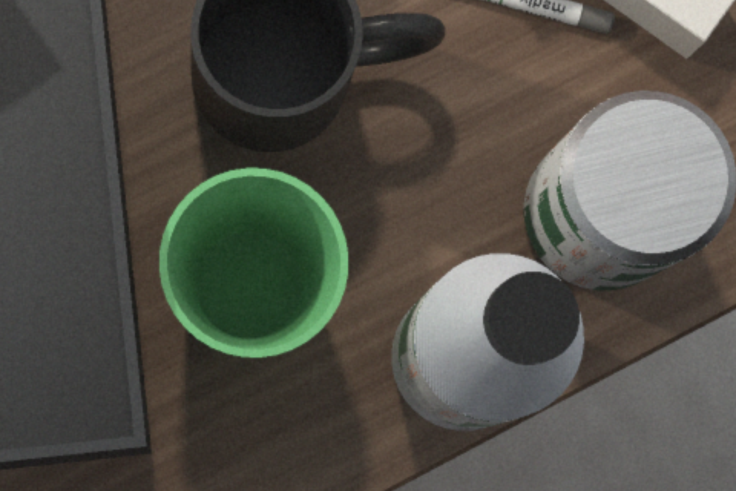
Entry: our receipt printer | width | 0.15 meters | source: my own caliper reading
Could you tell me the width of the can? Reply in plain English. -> The width across the can works out to 0.064 meters.
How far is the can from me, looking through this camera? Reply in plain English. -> Along the camera's viewing axis, the can is 0.974 meters out.
